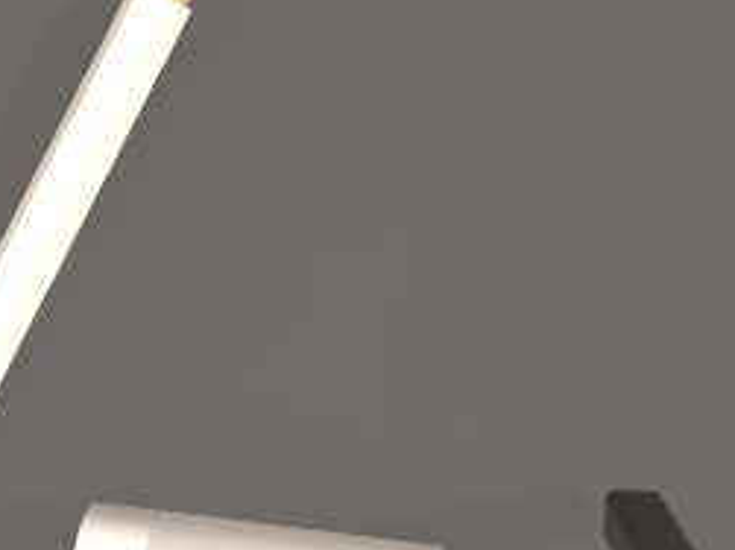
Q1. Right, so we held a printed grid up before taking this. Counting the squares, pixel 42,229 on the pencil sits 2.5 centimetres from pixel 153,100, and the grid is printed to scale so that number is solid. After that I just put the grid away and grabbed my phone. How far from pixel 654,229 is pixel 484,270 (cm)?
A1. 2.4

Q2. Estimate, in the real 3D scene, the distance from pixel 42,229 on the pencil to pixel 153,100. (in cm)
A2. 2.5

